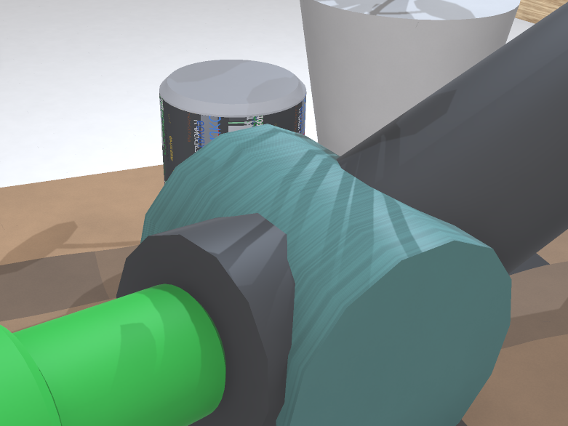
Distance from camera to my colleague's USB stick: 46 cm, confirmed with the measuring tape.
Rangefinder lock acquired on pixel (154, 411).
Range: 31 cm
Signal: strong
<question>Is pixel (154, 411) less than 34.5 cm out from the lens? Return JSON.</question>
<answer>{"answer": true}</answer>
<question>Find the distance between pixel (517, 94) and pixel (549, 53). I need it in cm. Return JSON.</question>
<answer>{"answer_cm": 3.5}</answer>
